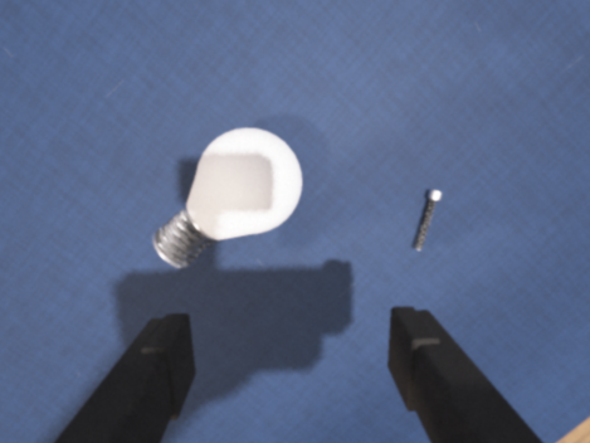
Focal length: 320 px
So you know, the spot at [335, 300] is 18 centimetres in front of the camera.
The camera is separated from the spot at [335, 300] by 18 centimetres.
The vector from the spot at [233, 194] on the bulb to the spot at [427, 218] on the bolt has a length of 10.3 centimetres.
